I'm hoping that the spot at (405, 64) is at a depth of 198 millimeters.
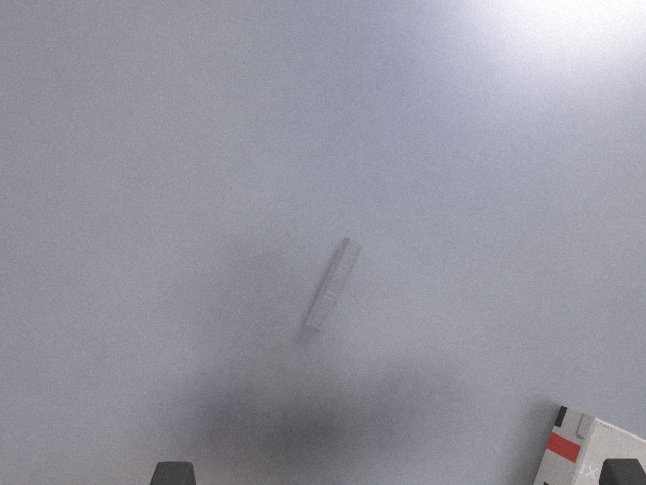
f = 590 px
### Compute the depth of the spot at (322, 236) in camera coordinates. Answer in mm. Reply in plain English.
Around 199 millimeters.

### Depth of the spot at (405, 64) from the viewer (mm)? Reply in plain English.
About 208 millimeters.

